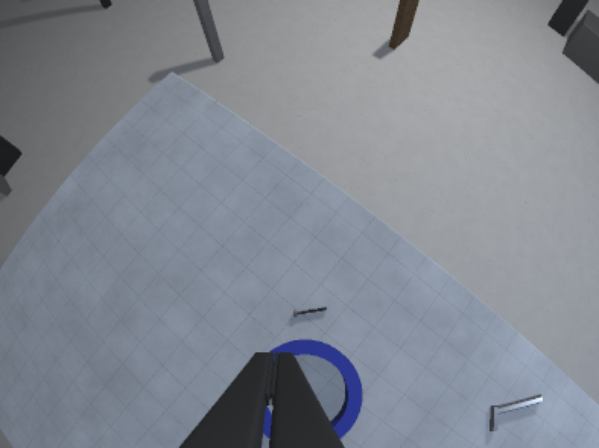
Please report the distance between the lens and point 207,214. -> 354mm.
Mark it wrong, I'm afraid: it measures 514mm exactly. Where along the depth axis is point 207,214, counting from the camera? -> 514mm.
